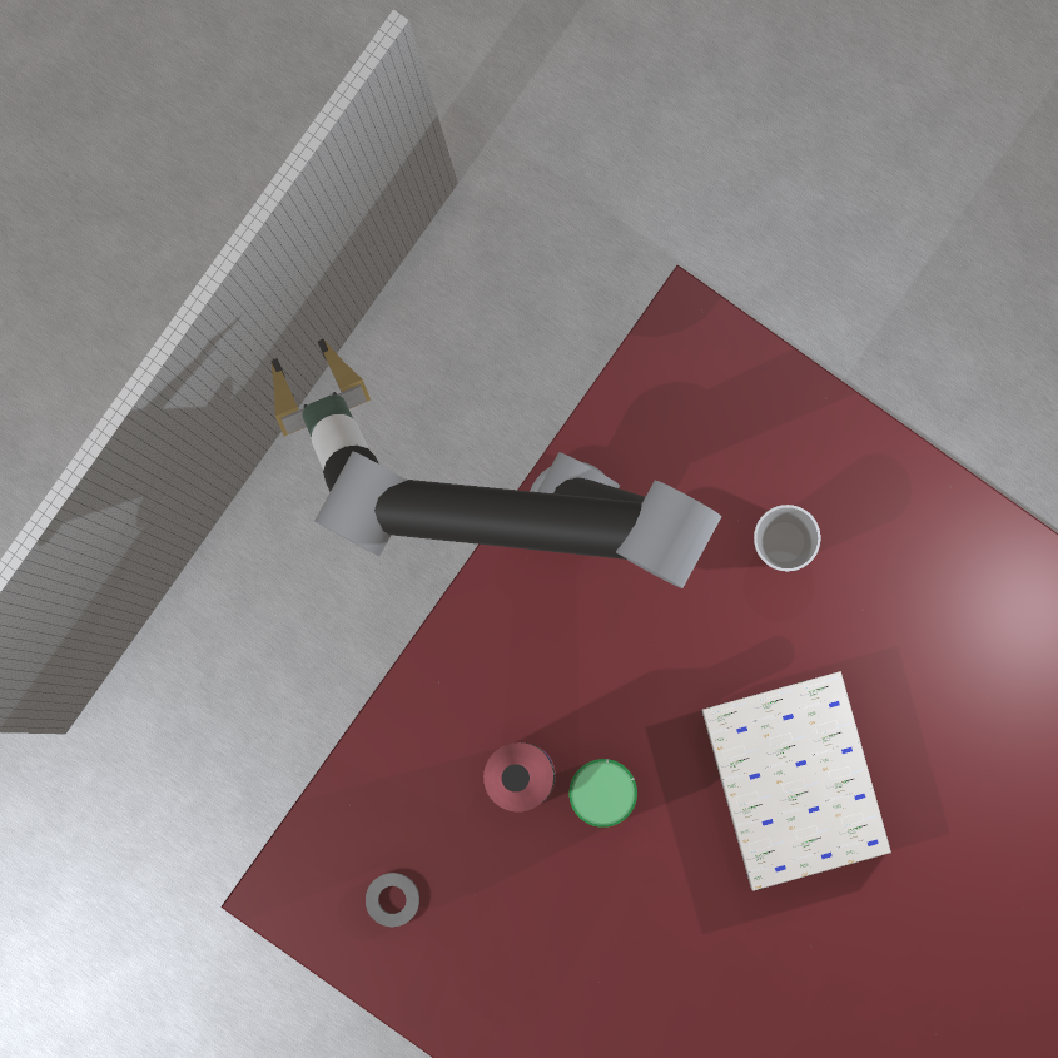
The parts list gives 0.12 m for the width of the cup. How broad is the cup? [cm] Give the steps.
Actual size = 12.0 cm (from the question)
So the width is 12.0 cm.
